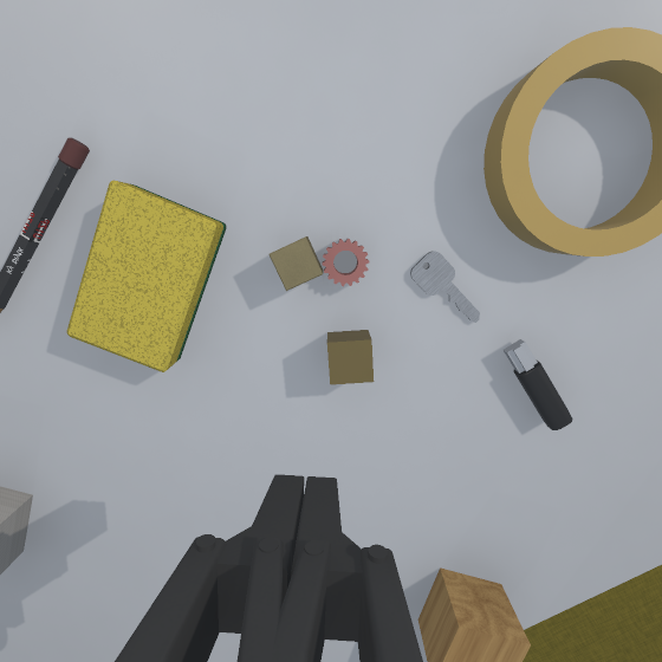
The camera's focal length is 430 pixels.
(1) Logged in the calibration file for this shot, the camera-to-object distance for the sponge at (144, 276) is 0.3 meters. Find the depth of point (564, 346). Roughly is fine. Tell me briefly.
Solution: Point (564, 346) is at a depth of 0.35 meters.
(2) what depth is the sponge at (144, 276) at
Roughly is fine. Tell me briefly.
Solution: In camera coordinates, the sponge at (144, 276) has a depth of 0.3 meters.
